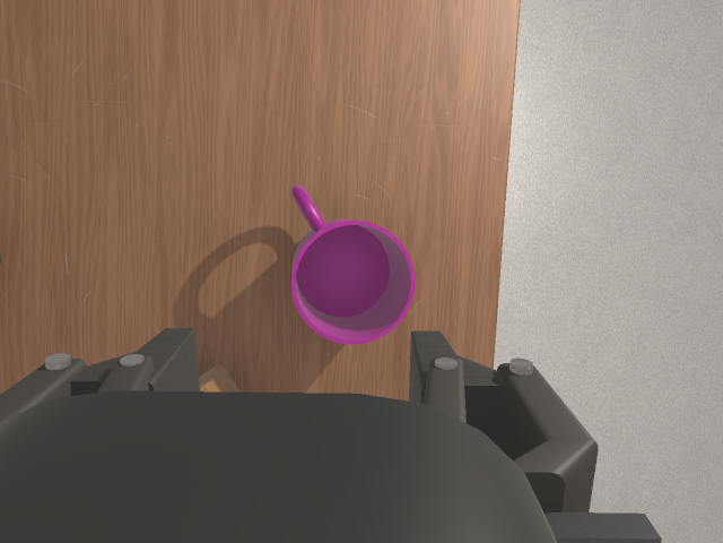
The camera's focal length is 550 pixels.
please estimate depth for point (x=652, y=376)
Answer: 1.395 m
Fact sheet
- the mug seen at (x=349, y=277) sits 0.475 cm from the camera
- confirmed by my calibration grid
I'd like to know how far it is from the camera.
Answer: 0.475 cm can't be right. It looks like about 0.475 m.
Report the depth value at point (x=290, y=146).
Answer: 0.462 m
